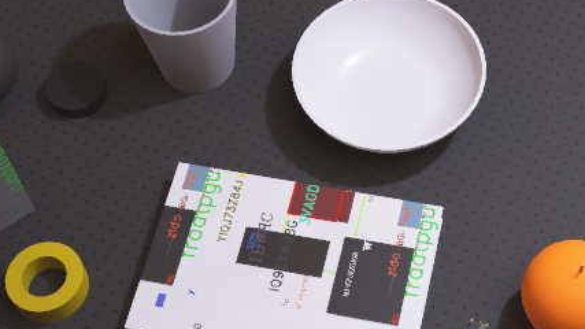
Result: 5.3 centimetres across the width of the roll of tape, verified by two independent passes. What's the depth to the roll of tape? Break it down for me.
True span ≈ 5.3 cm, as given
Edges: (12, 300), (82, 265)
Span in the image = √((82 − 12)² + (300 − 265)²) = 78 px
Focal length ≈ 1240 px
Distance from the camera = focal length × true span ÷ span in the image = 1240 × 5.3 ÷ 78 = 84.3 cm
